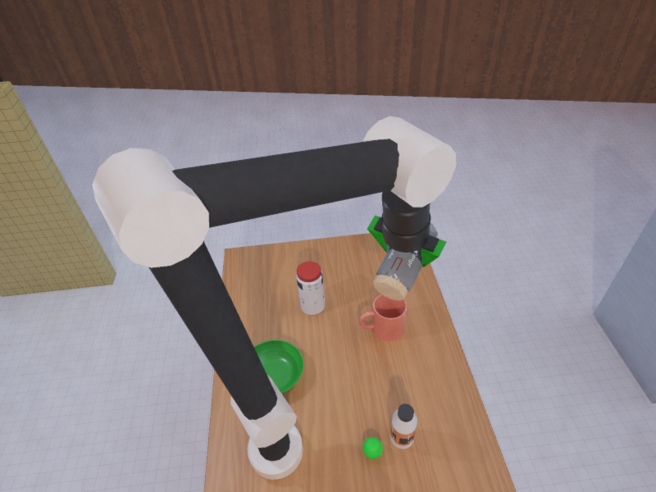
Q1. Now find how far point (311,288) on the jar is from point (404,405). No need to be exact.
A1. about 35 centimeters

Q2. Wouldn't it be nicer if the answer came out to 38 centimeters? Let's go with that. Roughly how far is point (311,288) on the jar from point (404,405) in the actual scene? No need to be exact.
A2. about 35 centimeters

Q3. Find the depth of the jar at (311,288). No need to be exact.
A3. about 108 centimeters

